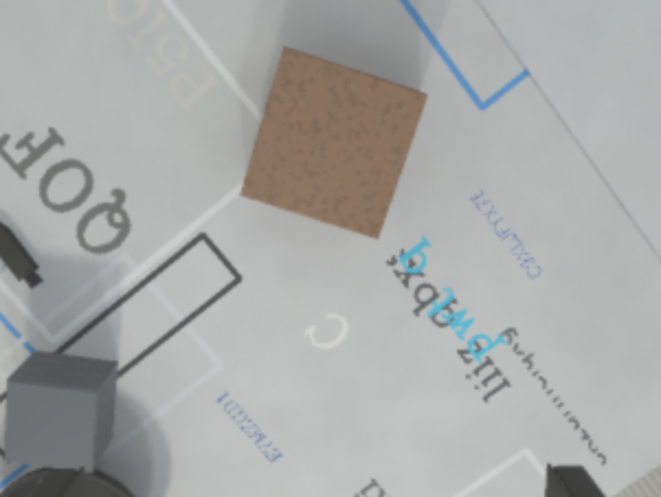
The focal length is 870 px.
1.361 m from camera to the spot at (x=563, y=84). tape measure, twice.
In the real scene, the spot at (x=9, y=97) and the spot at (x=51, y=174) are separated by 0.05 m, point to point.
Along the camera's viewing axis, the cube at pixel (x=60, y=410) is 0.502 m out.
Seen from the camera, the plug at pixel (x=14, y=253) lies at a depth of 0.529 m.
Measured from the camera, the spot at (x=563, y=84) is 1.361 m away.
